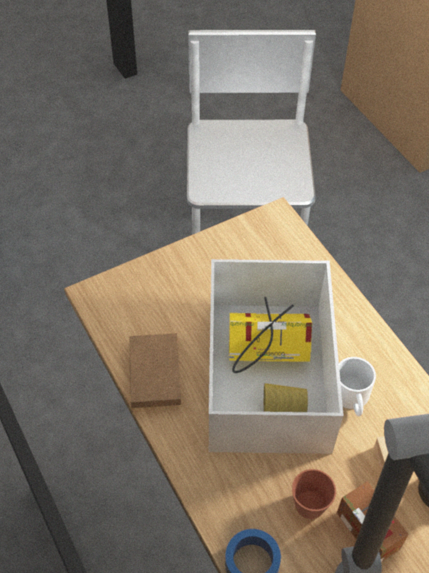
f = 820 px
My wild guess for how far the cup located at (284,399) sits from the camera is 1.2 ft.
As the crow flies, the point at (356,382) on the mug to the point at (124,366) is 1.7 ft.
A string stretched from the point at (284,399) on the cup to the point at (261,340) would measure 0.5 ft.
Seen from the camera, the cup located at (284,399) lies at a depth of 5.7 ft.
